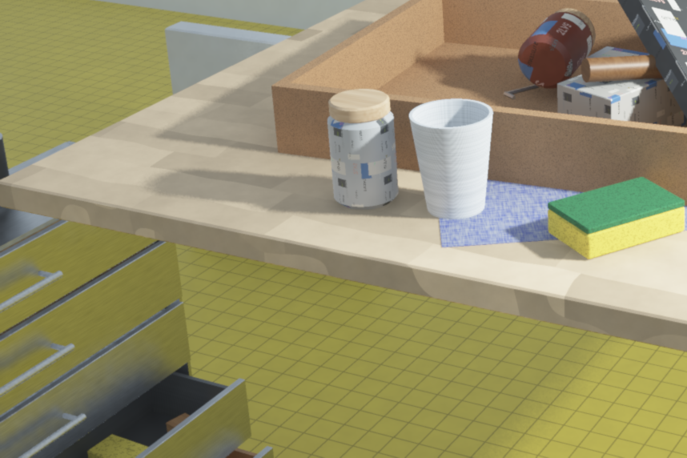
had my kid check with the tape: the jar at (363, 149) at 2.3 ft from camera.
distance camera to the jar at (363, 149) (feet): 2.3
